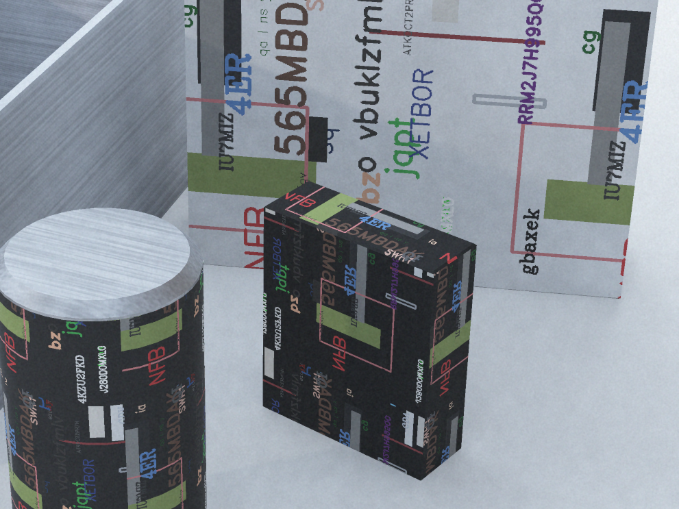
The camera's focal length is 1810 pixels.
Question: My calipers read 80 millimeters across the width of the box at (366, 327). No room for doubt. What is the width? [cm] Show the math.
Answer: Real size = 8.0 cm (your figure)
Answer: 8.0 cm
